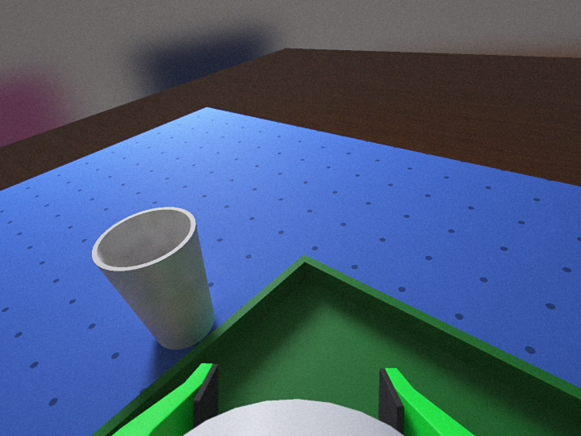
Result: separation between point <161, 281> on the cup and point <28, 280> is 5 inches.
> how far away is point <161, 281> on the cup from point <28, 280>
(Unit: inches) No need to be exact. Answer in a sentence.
Measured in 3D, the distance from point <161, 281> on the cup to point <28, 280> is 5 inches.
